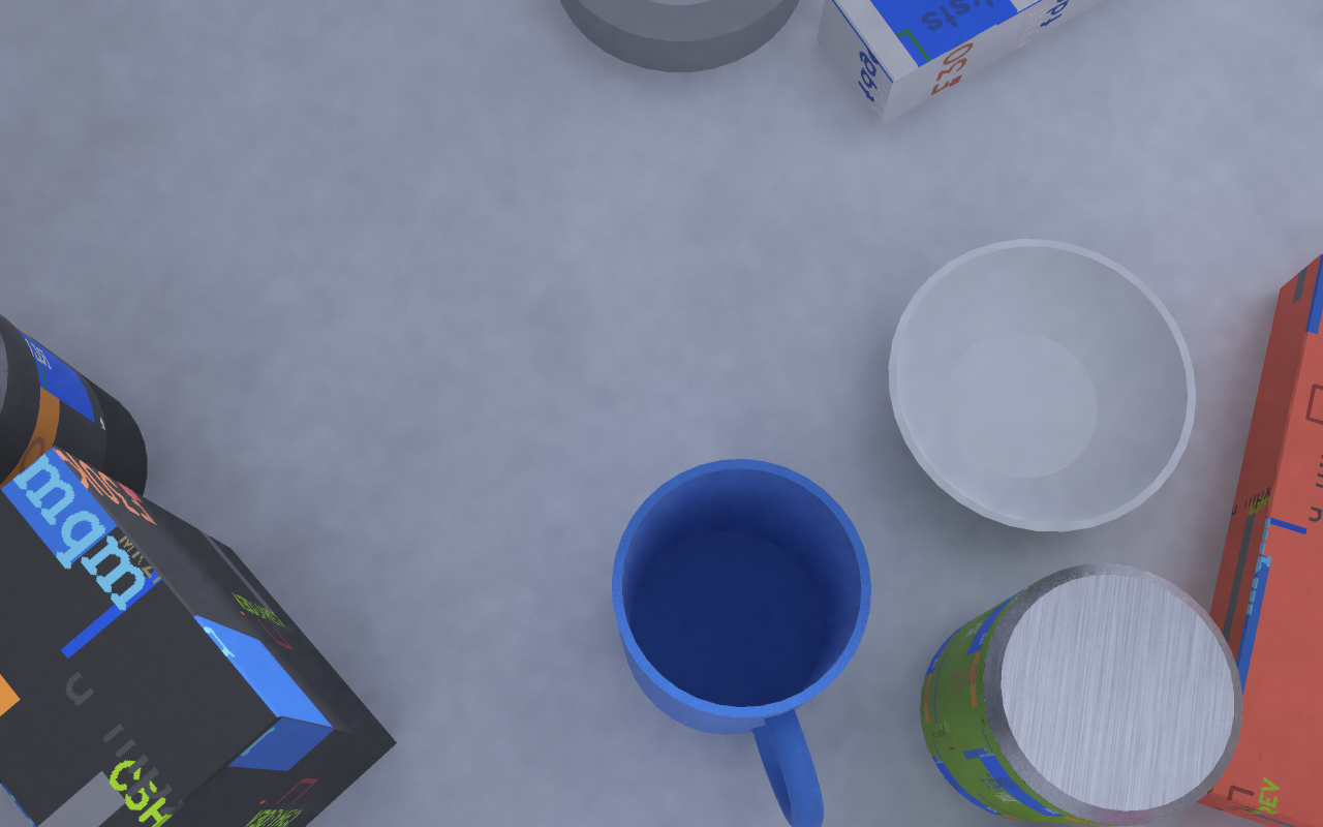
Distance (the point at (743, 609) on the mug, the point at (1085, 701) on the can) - 0.145 metres
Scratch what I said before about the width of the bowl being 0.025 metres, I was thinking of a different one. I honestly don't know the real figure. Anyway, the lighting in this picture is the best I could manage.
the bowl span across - 0.11 metres
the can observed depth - 0.389 metres
